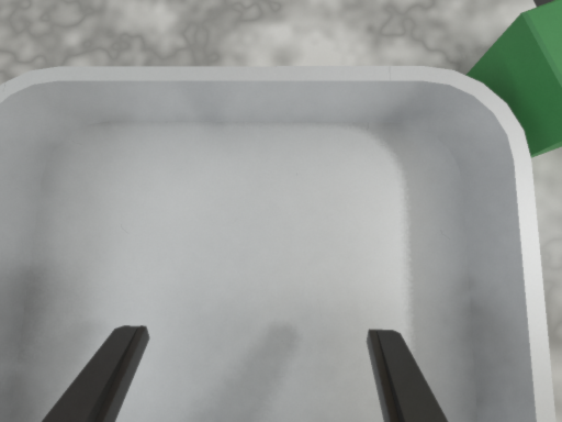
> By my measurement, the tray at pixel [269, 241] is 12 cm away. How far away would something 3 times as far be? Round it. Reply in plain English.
Going by the figure you gave, it's 36 cm.
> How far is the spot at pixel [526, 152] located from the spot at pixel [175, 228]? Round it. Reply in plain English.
The vector from the spot at pixel [526, 152] to the spot at pixel [175, 228] has a length of 11 cm.
